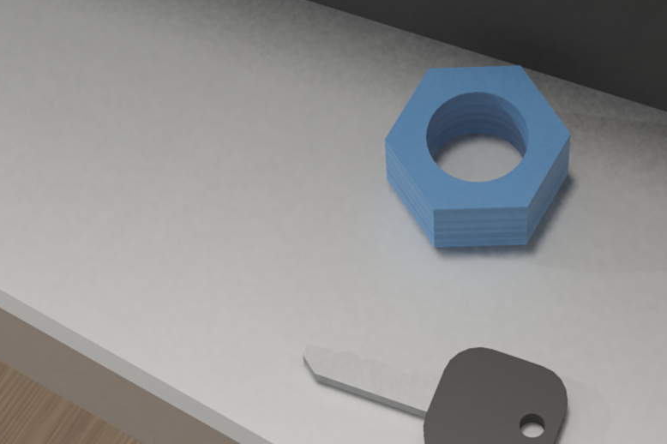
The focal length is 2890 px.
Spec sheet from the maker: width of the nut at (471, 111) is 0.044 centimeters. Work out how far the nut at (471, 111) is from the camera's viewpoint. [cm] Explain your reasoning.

0.044 centimeters can't be right, so I'll go by the picture.
Real span: about 2.9 cm
Edges: (386, 159), (568, 153)
Span in pixels = sqrt((568 - 386)^2 + (159 - 153)^2) = 182 px
Depth = focal length * real span / span in pixels = 2890 * 2.9 / 182 = 46.0 cm
